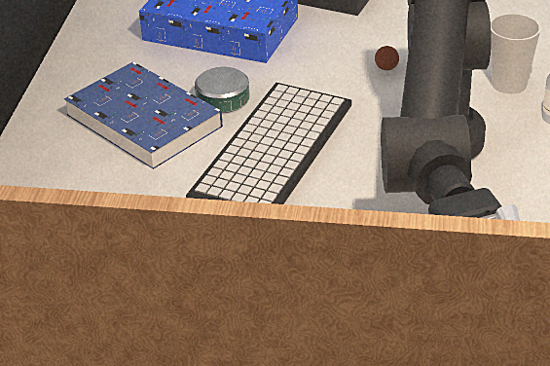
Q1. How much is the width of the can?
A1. Somewhere near 0.08 m.

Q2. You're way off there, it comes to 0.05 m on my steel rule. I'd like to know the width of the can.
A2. 0.05 m, as you mentioned.

